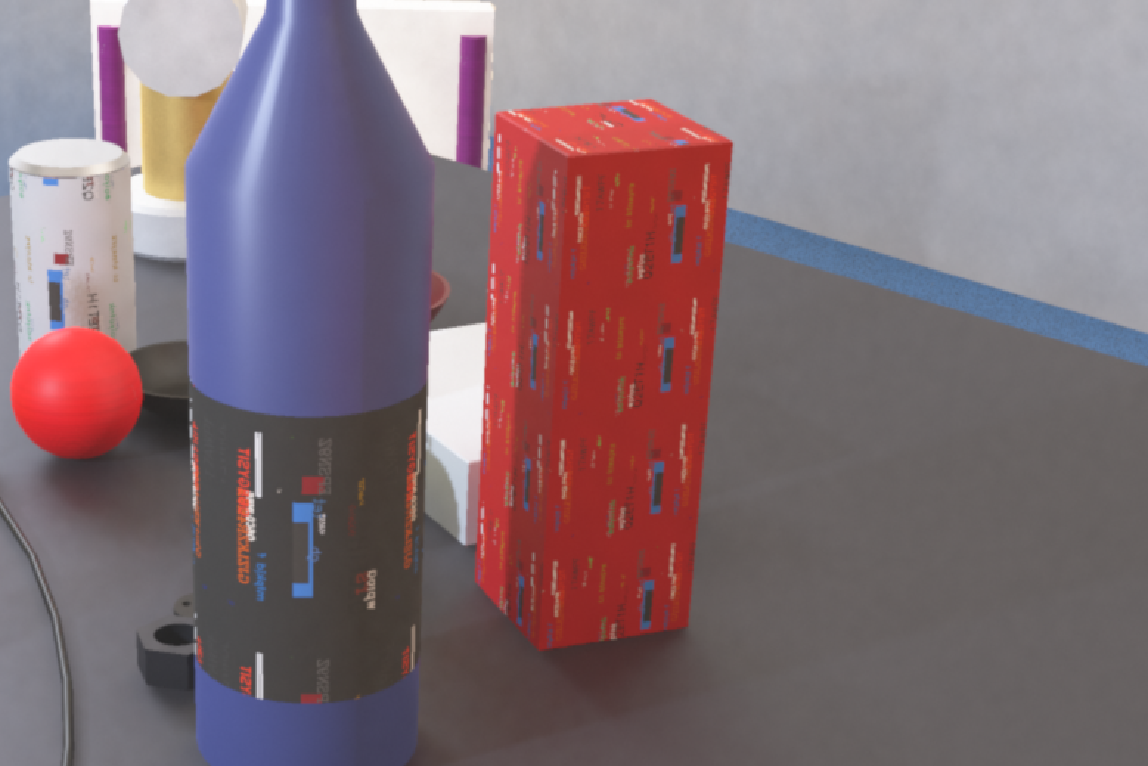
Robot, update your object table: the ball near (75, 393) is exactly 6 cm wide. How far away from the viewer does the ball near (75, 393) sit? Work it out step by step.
Actual size = 6.0 cm (from the question)
Edges: (11, 393), (140, 393)
Apparent size = 140 - 11 = 129 px
Focal length ≈ 2180 px
Distance = focal length * actual size / apparent size = 2180 * 6.0 / 129 = 101.4 cm
